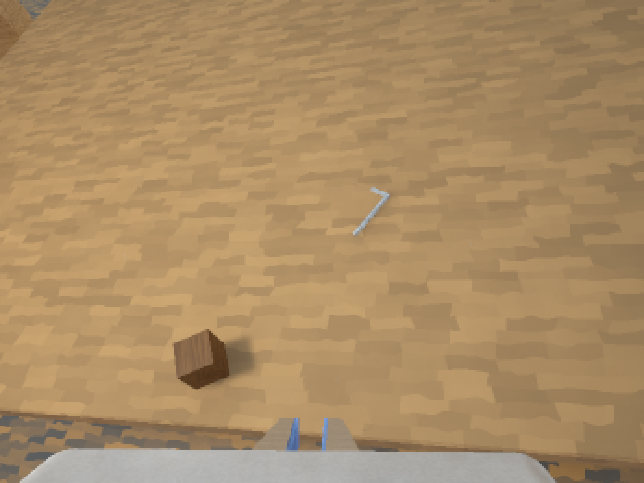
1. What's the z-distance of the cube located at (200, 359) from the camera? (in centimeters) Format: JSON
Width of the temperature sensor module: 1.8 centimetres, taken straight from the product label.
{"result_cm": 36.3}
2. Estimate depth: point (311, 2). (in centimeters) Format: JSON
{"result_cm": 72.4}
